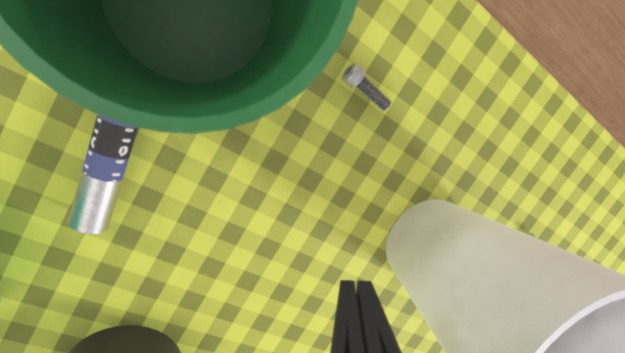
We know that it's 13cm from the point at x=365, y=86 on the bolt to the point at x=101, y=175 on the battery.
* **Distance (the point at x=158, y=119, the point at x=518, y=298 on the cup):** 14cm
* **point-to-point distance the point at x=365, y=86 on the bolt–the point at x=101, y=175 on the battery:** 13cm
